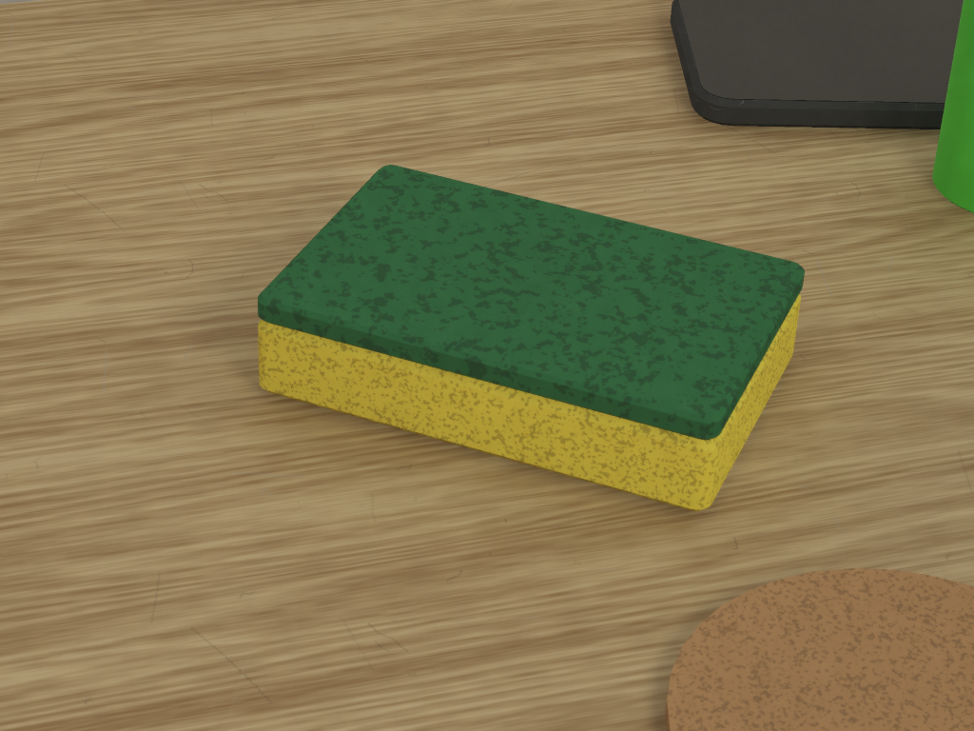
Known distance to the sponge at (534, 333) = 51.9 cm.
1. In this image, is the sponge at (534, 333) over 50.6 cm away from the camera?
yep
